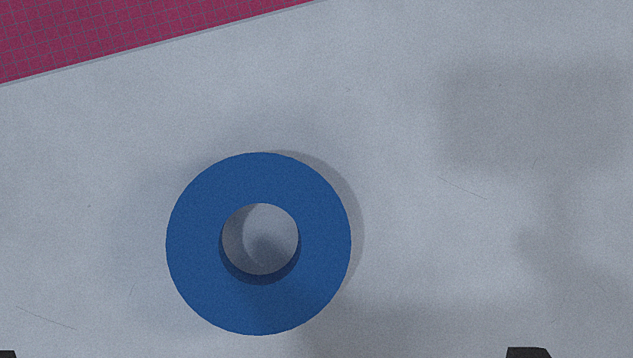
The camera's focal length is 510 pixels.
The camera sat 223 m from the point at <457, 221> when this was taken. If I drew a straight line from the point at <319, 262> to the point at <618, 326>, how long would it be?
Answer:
Approximately 147 mm.
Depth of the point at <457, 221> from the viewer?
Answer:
About 223 mm, going by the photo. Is 223 m a typo?
